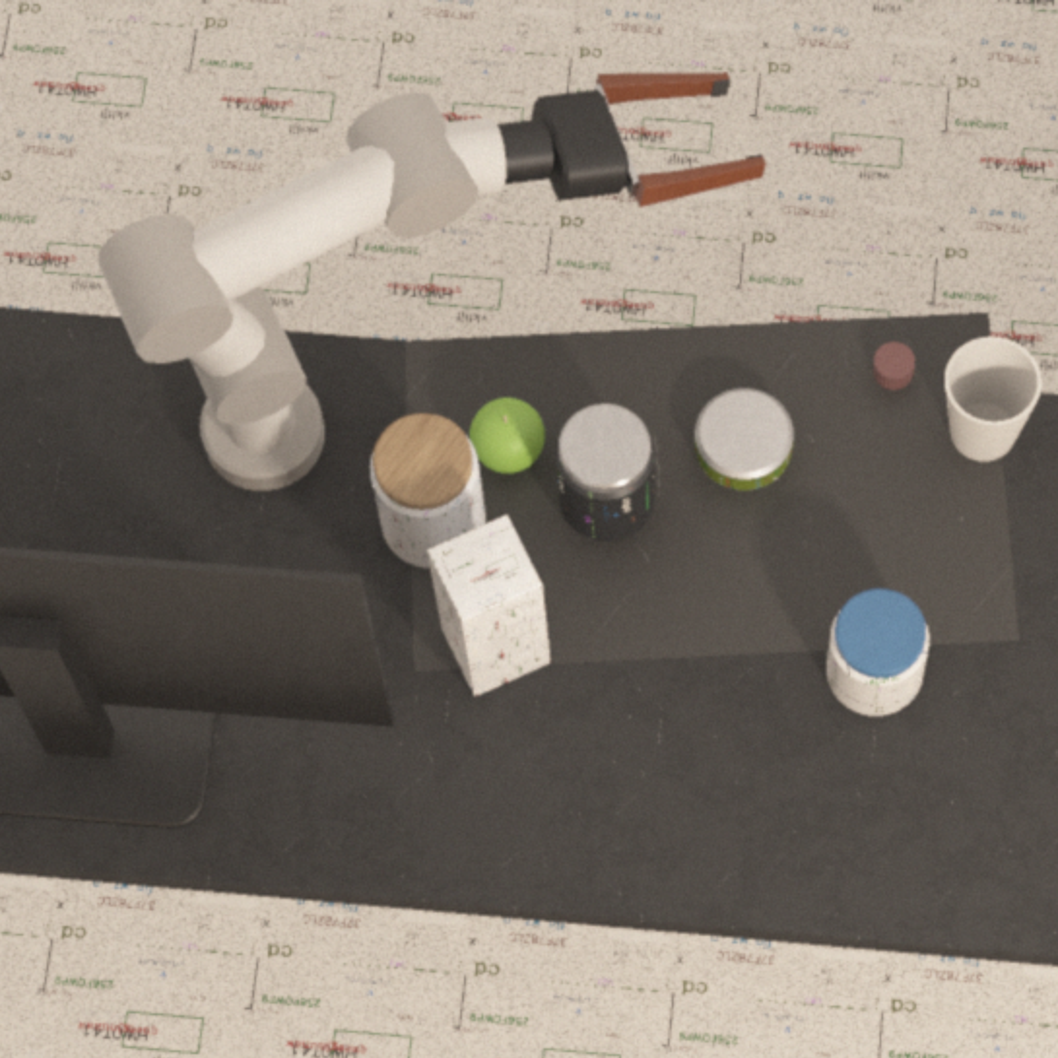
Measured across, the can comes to 0.08m.
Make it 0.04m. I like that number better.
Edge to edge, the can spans 0.08m.
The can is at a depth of 3.05m.
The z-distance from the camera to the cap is 3.08m.
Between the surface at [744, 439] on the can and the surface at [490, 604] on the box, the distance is 0.33m.
